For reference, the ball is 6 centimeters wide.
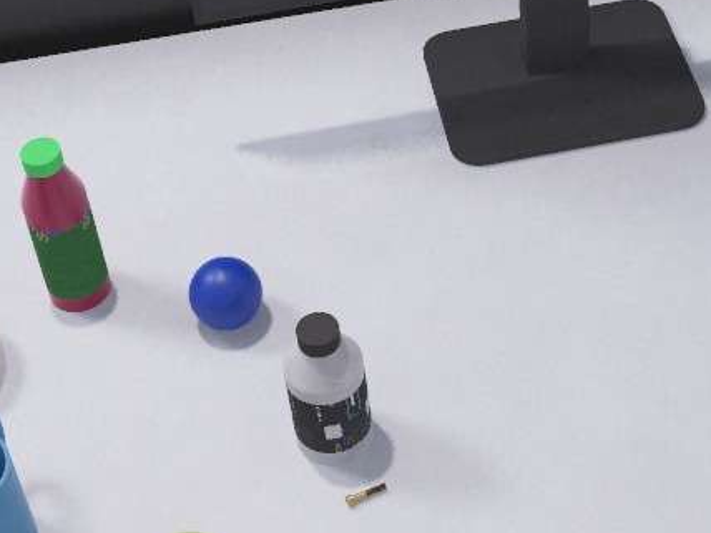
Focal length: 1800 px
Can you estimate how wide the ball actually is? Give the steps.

Physical span = 6.0 cm (from the question)
So the width is 6.0 cm.
